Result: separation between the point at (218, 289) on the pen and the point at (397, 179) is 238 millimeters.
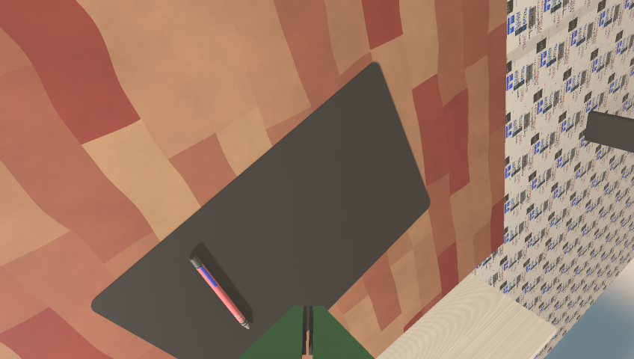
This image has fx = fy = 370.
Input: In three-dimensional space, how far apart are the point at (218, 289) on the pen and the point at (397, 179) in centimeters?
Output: 23.8 centimetres.
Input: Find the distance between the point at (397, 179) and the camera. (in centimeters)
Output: Roughly 45.2 centimetres.
